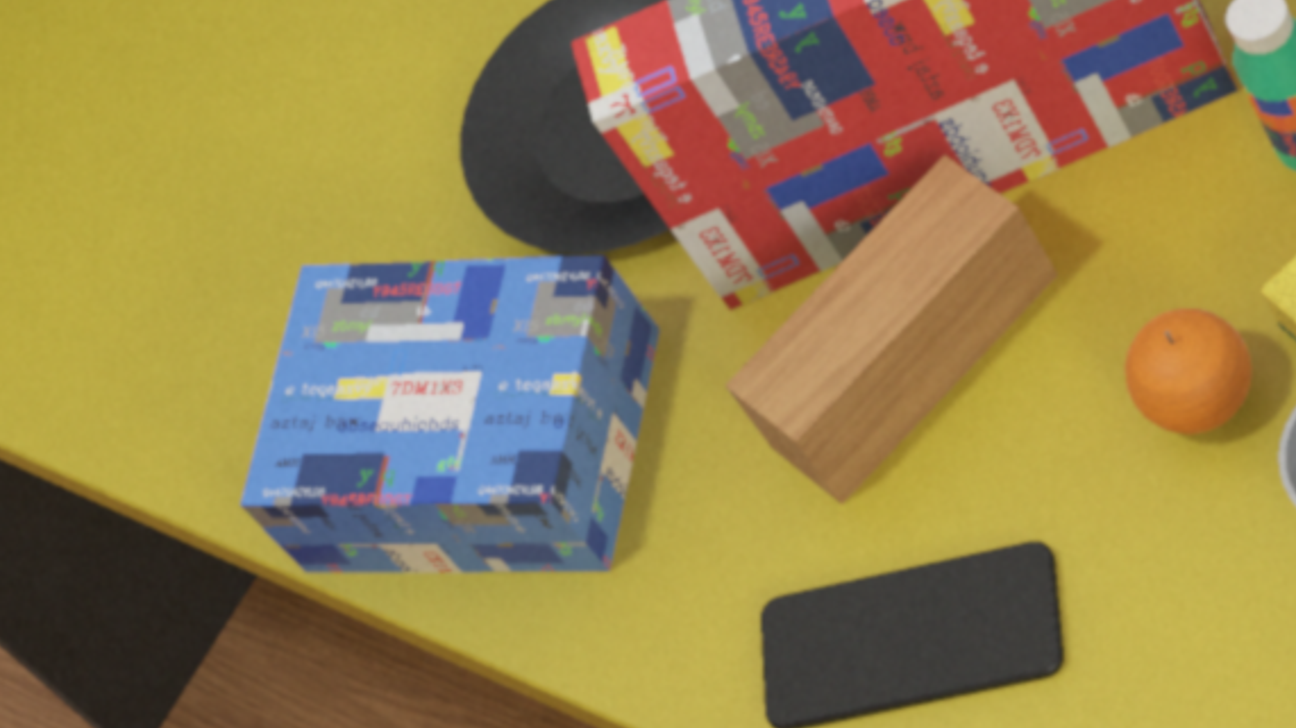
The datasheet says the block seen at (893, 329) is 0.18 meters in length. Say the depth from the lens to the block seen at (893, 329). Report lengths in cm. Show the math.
Physical size ≈ 18.0 cm (as stated)
Edges: (776, 452), (1011, 202)
Size in pixels = √((1011 − 776)² + (452 − 202)²) = 343 px
Focal length ≈ 4220 px
Distance = focal length × physical size ÷ size in pixels = 4220 × 18.0 ÷ 343 = 221.5 cm
